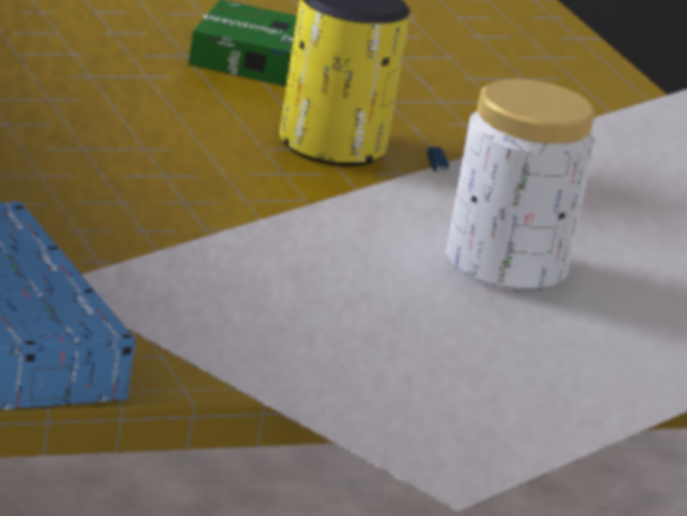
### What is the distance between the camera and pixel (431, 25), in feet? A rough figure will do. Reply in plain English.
The camera is separated from pixel (431, 25) by 8ft.

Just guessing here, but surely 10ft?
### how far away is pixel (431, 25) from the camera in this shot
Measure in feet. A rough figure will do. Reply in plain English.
The distance from the camera to pixel (431, 25) is 8ft.

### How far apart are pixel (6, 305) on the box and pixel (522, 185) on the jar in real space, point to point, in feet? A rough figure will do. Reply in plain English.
Taking depth into account, pixel (6, 305) on the box and pixel (522, 185) on the jar are 1ft apart.

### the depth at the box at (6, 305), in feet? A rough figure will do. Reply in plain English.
The box at (6, 305) is at a depth of 6ft.

